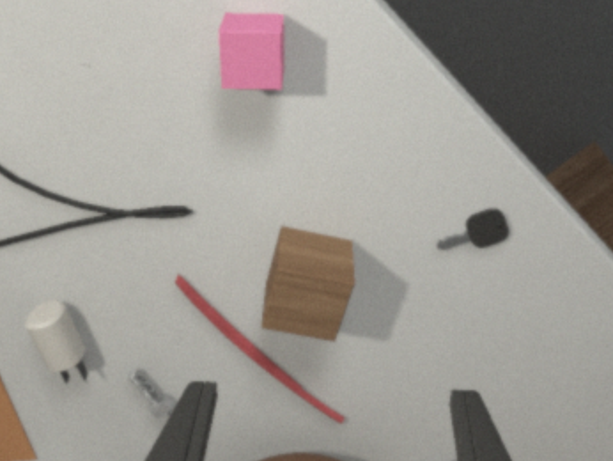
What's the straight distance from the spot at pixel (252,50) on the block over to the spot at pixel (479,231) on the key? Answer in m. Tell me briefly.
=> About 0.185 m.
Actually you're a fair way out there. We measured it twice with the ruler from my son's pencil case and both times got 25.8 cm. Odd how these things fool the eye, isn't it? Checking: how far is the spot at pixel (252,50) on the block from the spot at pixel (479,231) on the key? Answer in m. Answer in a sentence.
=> The answer is 0.258 m.
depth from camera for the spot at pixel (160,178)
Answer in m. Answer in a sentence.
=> The depth is 0.616 m.
